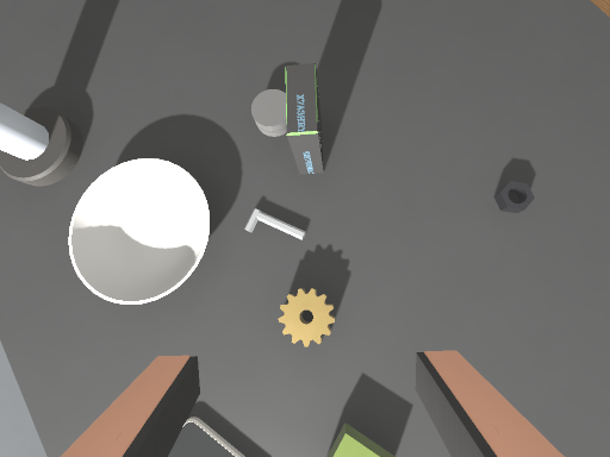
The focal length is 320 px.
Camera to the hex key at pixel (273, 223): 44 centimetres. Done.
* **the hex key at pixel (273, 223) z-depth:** 44 centimetres
